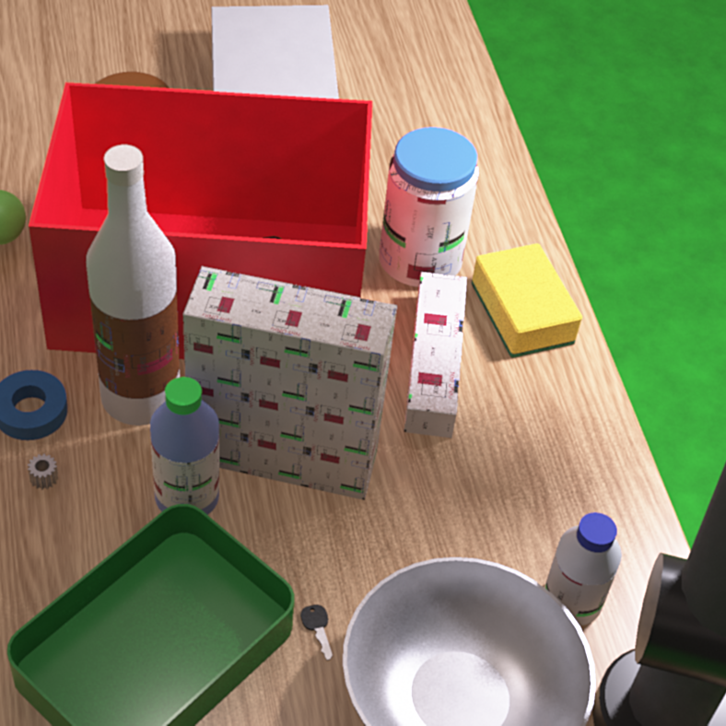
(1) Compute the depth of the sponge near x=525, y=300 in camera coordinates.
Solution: 4.6 ft
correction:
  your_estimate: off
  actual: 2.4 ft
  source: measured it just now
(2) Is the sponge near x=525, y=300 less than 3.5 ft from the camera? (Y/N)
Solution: Y
